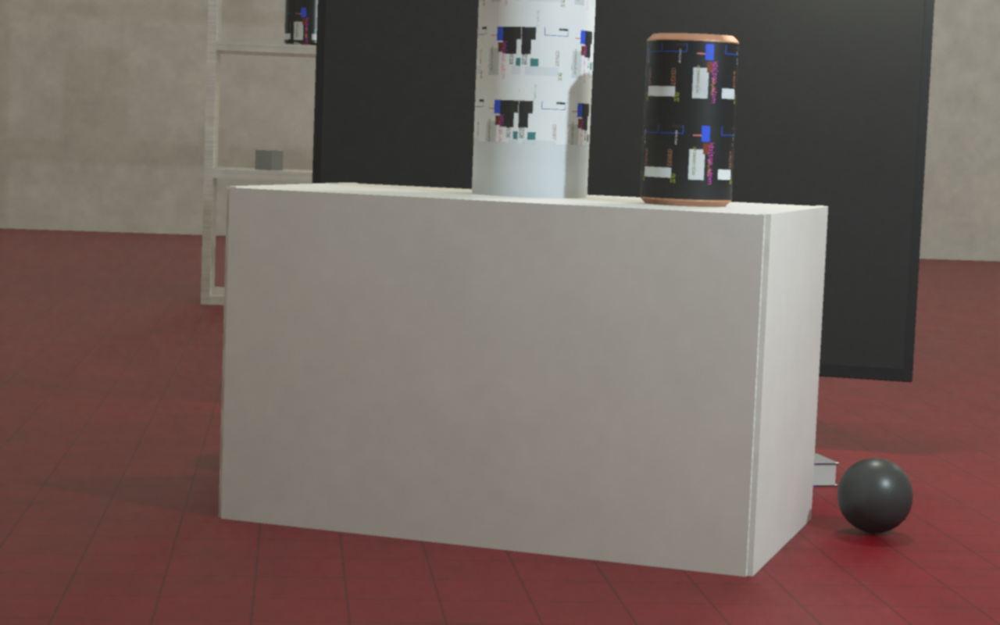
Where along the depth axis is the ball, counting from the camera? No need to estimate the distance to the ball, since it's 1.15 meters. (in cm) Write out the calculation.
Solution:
Depth: about 115.0 cm (your figure)
There's nothing to calculate: the depth is 115.0 cm.
